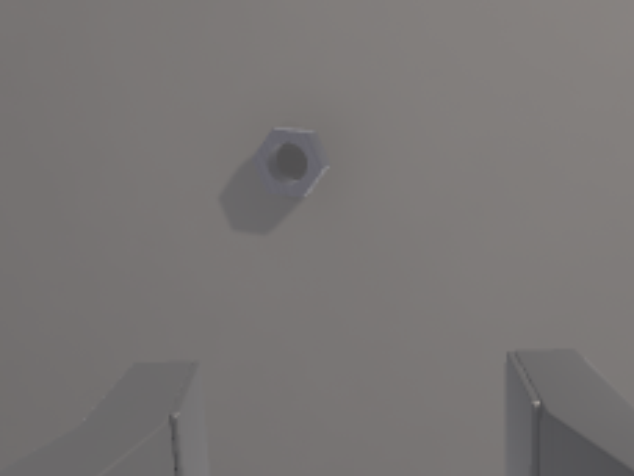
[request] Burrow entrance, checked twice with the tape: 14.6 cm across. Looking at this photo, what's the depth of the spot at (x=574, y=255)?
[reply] approx. 30.7 cm
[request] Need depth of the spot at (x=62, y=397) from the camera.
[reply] approx. 37.4 cm
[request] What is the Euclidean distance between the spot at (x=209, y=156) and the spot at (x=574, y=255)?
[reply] approx. 15.4 cm
